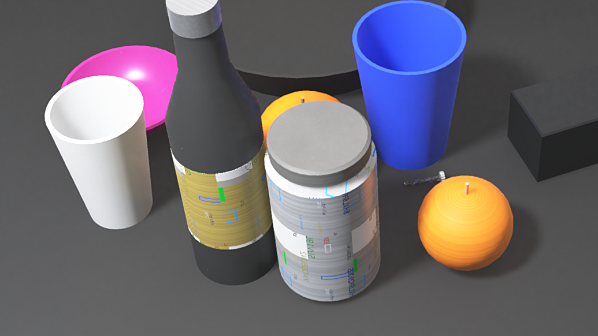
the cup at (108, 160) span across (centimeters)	5.9
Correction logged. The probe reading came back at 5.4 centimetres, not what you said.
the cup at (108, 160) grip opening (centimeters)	5.4
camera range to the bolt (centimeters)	78.6
